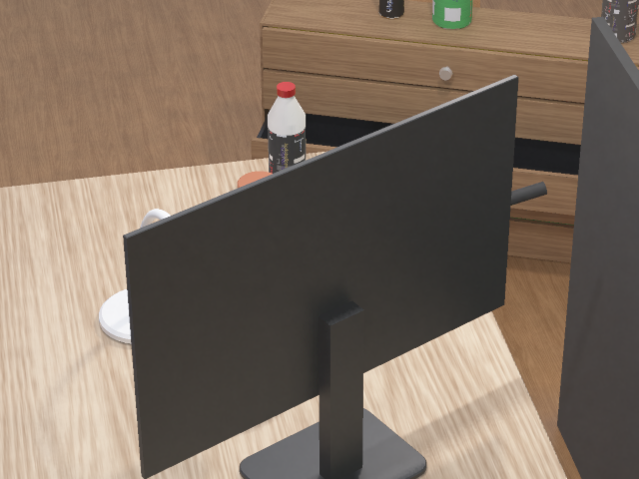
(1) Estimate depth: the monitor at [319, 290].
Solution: 2.48 m
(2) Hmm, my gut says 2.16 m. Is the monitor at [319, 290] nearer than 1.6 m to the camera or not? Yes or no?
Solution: no
